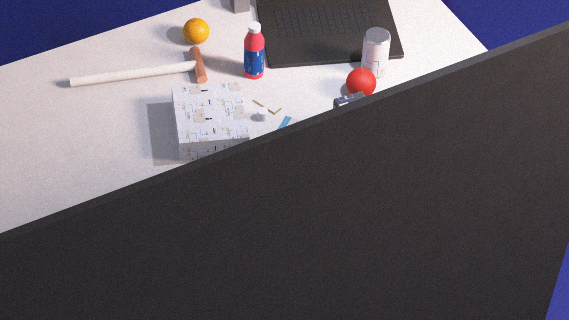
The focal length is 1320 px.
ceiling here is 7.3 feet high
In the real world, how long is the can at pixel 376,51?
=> roughly 0.4 feet
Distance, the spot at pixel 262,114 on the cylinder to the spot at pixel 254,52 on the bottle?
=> roughly 0.5 feet
